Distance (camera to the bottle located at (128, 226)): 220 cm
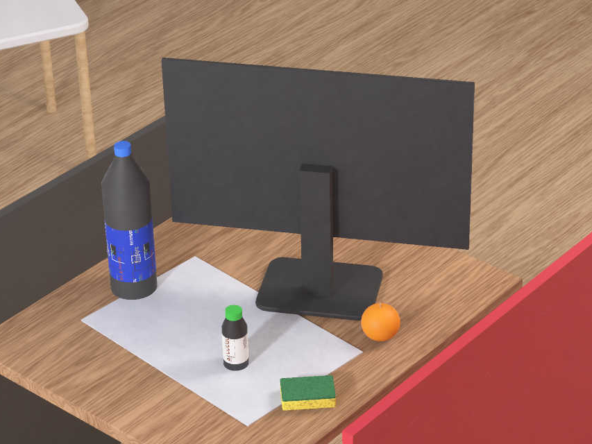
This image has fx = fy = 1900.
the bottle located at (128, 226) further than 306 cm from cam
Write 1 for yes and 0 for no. 0
